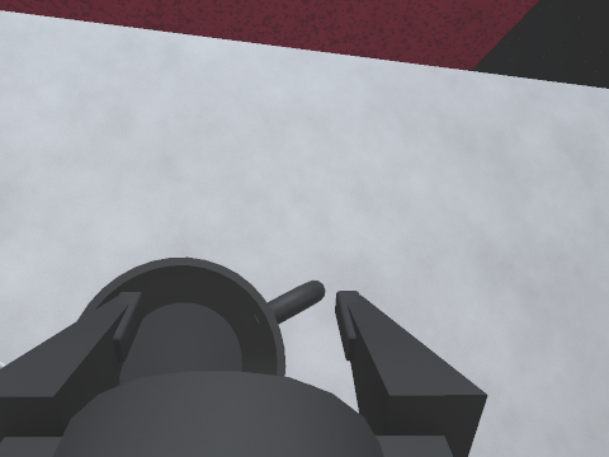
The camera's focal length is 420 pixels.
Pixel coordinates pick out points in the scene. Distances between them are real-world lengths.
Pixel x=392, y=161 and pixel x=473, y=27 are 47.6 centimetres apart.
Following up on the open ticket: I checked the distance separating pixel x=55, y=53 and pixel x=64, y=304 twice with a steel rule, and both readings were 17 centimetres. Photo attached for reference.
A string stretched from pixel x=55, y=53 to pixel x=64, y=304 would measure 17 centimetres.
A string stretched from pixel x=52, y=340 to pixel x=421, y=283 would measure 23.5 centimetres.
